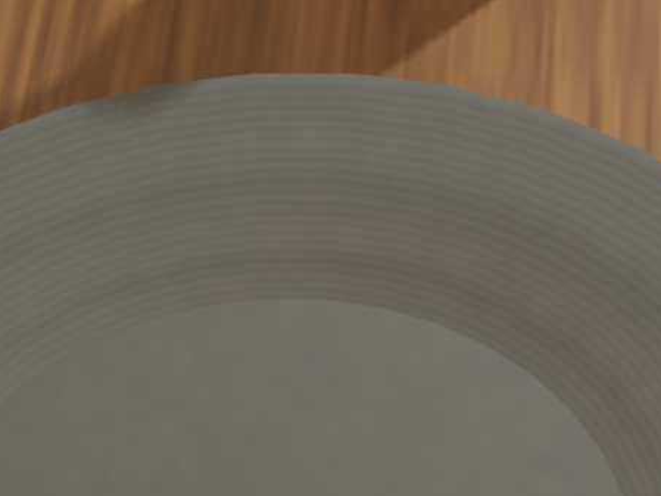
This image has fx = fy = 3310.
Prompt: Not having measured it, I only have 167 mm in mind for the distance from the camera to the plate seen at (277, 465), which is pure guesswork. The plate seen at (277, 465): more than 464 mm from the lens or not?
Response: yes

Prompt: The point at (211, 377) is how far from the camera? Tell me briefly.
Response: Somewhere near 629 mm.

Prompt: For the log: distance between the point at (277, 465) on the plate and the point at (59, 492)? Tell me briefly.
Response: Somewhere around 41 mm.

